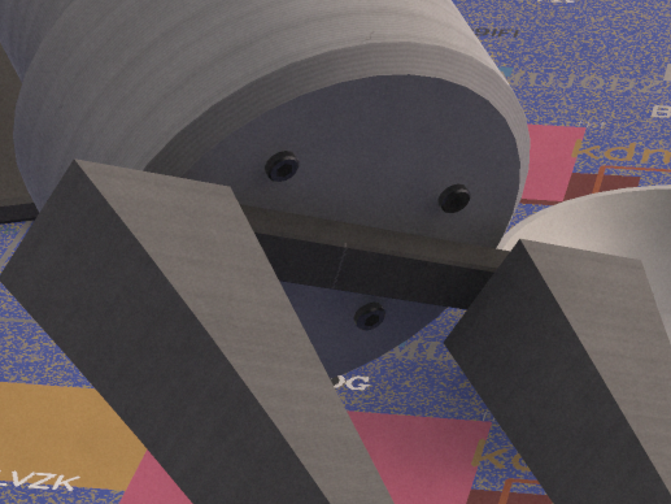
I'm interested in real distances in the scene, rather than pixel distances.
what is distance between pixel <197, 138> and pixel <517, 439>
7.1 cm

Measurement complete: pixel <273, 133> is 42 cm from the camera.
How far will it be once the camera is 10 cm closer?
32 cm

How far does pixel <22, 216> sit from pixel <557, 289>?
64.8 cm

